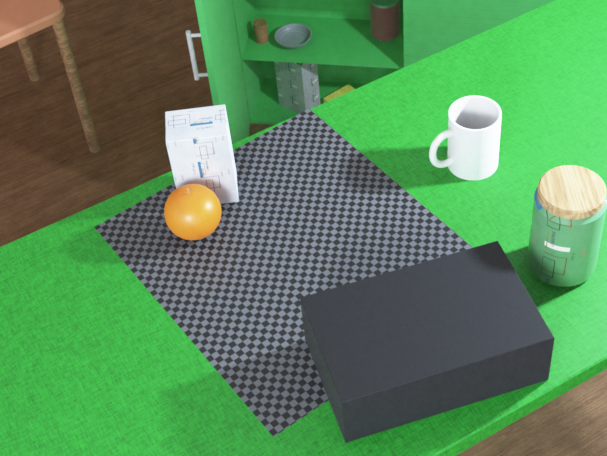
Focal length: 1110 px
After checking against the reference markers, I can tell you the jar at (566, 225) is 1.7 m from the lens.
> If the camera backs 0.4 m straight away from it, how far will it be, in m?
2.1
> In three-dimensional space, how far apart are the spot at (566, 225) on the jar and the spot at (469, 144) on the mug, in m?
0.29
